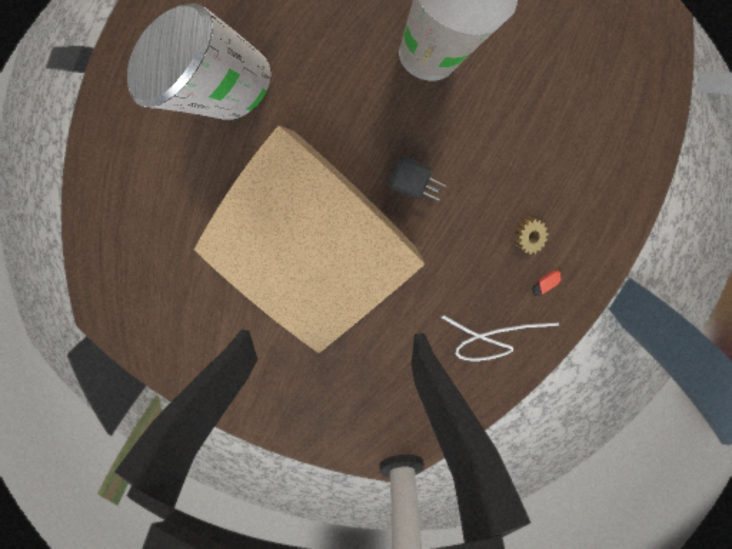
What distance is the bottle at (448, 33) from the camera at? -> Approx. 3.7 inches
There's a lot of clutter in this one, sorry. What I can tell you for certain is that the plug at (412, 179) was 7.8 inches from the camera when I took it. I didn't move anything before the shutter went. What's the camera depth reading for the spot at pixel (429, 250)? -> Approx. 10.4 inches
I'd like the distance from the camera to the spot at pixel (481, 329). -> Approx. 12.1 inches
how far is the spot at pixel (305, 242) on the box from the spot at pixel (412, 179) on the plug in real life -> Approx. 4.1 inches
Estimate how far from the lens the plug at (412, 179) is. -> 7.8 inches
